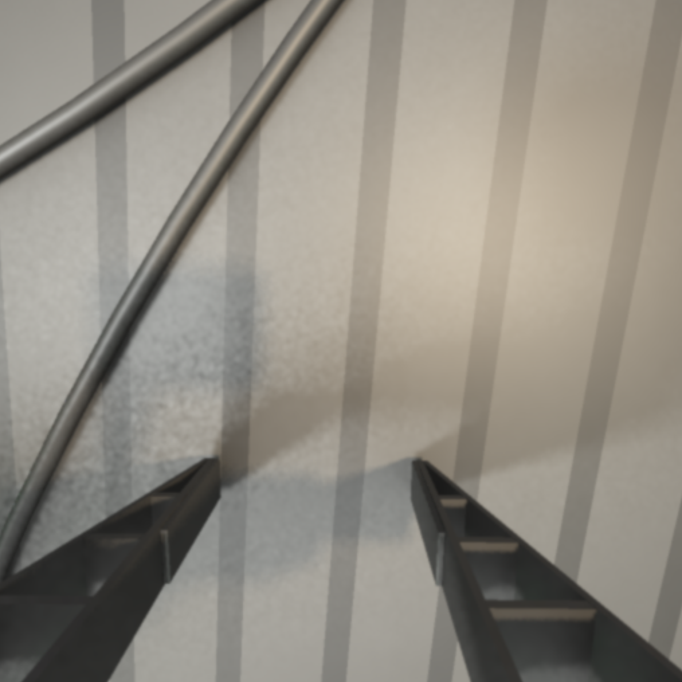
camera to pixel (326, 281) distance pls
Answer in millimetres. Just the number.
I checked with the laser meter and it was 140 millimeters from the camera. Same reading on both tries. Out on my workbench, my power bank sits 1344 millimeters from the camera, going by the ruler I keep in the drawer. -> 140
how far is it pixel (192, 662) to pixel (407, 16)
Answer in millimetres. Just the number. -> 276
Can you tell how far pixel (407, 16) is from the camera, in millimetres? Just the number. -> 124
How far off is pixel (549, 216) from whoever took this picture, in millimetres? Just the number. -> 134
